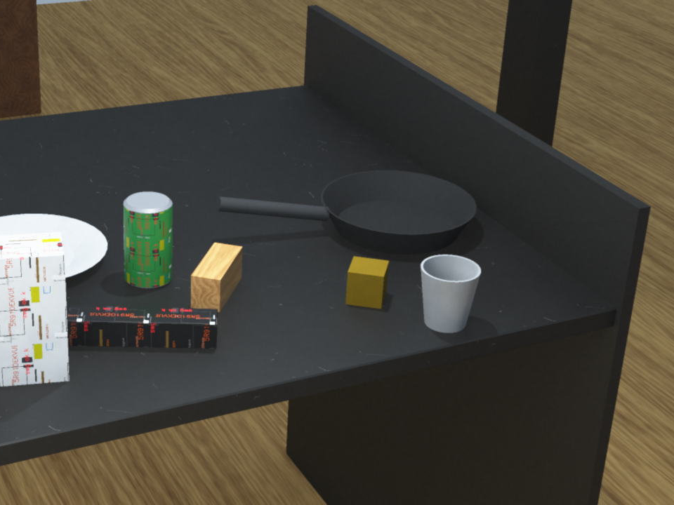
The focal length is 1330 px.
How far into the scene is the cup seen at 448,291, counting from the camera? 173 cm.
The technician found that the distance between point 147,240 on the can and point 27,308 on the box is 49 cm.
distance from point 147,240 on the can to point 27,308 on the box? 49 cm.
